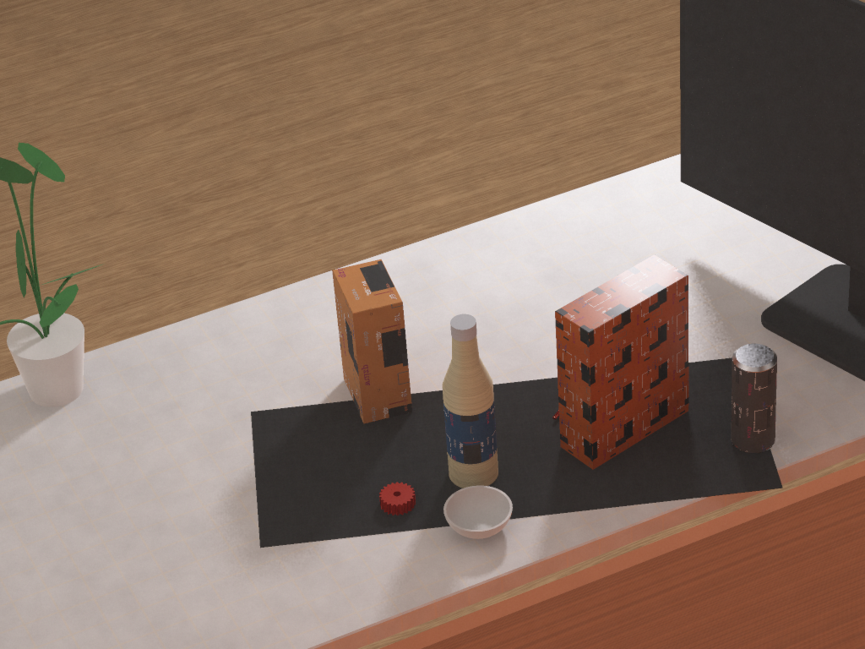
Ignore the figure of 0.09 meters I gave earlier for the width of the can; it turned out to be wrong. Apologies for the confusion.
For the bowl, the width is 0.08 meters.
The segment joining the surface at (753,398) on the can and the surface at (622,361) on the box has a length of 0.16 meters.
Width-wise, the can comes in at 0.05 meters.
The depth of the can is 3 meters.
